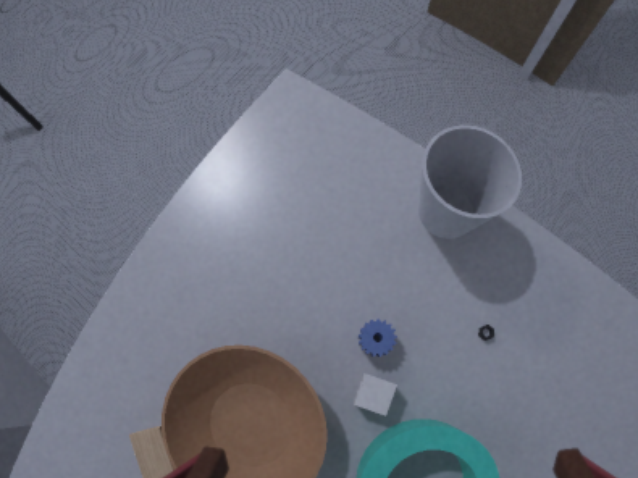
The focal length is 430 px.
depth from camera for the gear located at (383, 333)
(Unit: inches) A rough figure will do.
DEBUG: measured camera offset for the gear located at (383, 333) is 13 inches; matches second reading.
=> In camera coordinates, the gear located at (383, 333) has a depth of 13 inches.
